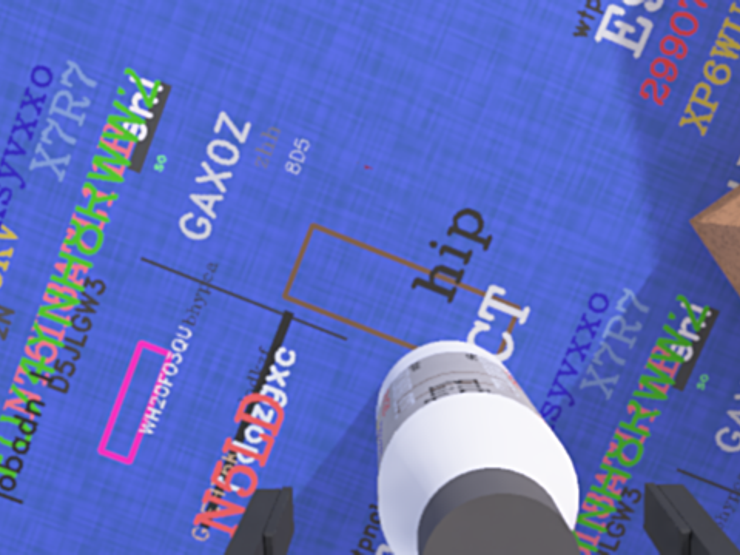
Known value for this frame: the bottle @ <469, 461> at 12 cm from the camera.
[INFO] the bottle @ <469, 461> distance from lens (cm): 12
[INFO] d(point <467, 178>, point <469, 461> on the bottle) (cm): 8
